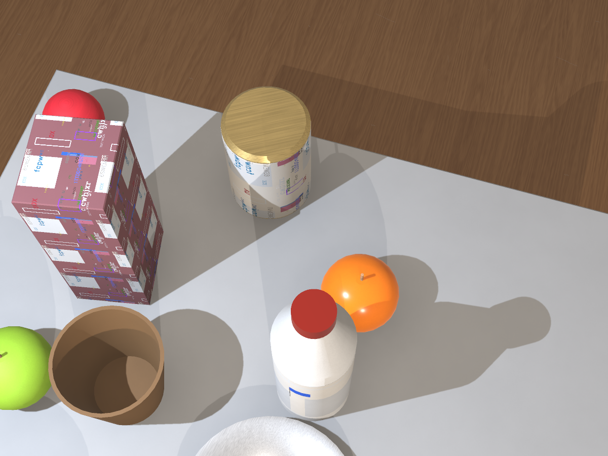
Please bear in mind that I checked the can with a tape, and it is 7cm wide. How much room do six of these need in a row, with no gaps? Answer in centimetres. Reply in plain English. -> That would be 42cm.
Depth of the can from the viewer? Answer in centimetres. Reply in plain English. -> The can sits 68cm from the camera.
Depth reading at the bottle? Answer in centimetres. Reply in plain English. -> Relative to the camera, the bottle sits at a depth of 57cm.
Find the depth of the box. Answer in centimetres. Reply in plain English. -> Measured from the camera, the box is 57cm away.
